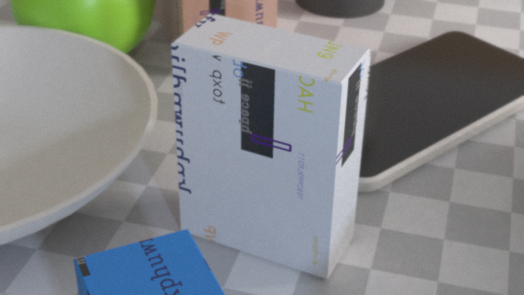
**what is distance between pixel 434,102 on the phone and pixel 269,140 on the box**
15.2 centimeters

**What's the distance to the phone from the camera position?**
43.4 centimeters

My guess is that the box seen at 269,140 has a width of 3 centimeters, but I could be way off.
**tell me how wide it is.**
7.3 centimeters

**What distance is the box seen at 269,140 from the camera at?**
31.1 centimeters

